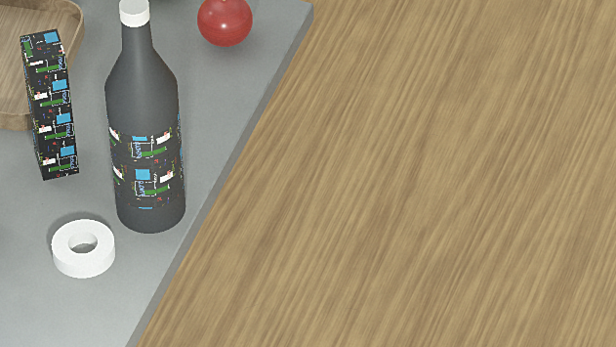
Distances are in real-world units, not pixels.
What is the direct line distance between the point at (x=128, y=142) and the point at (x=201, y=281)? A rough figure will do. Around 1 m.
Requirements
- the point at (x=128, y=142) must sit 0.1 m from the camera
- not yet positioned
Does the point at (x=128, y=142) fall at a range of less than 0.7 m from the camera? No
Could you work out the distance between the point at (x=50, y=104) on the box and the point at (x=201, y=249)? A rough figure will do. roughly 1 m
